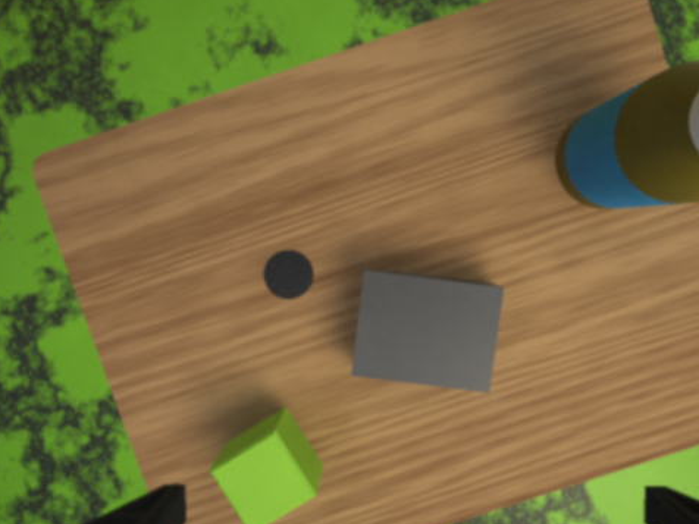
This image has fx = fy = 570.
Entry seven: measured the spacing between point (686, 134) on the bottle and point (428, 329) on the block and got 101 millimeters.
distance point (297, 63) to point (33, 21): 102 millimeters.
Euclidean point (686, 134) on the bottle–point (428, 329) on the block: 101 millimeters.
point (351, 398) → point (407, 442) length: 28 millimeters.
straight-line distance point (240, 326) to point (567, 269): 129 millimeters.
